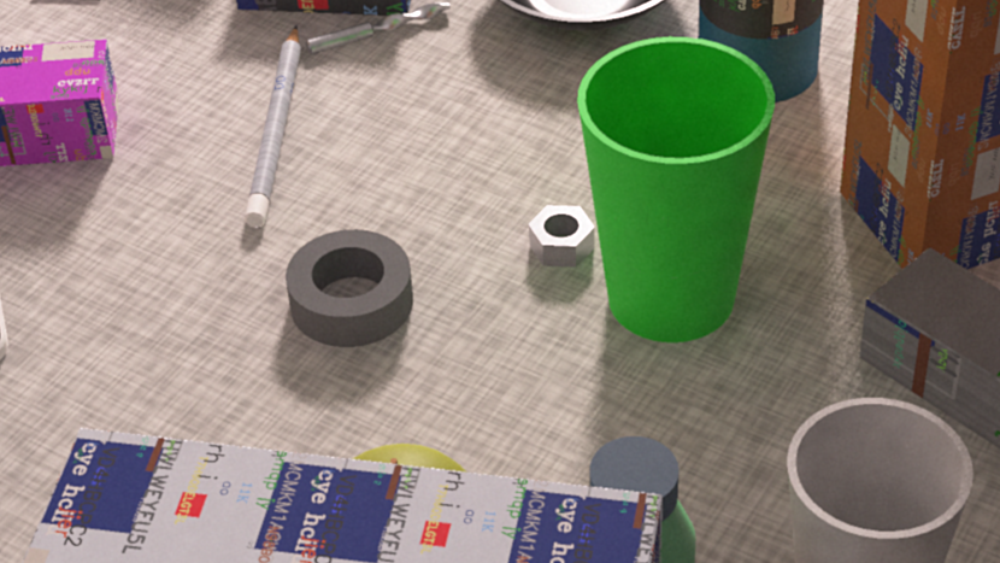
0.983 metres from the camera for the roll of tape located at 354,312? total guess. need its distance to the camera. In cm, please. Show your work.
Physical span ≈ 5.4 cm
Edges: (288, 297), (411, 279)
Span in the image = sqrt((411 - 288)^2 + (297 - 279)^2) = 124 px
Focal length ≈ 2120 px
Distance from the camera = focal length * physical span / span in the image = 2120 * 5.4 / 124 = 92.3 cm
